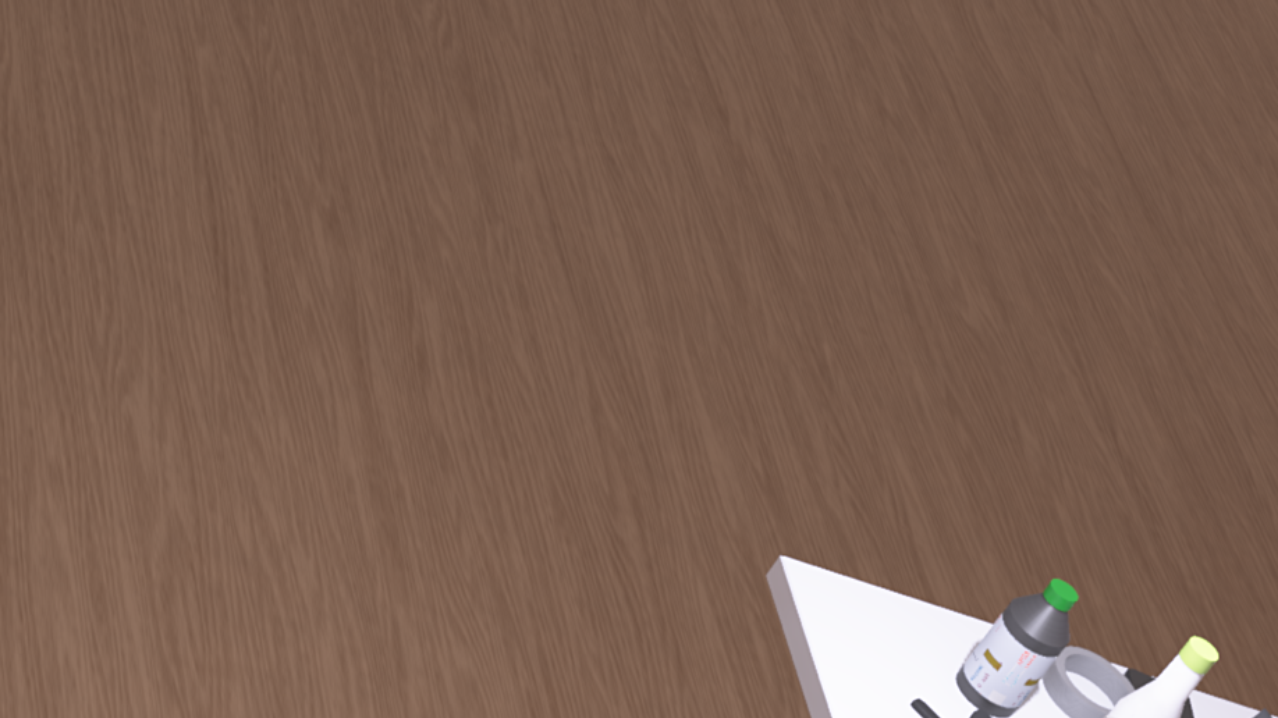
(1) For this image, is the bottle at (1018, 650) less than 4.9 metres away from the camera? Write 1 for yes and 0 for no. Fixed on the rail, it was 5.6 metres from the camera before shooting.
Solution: 0
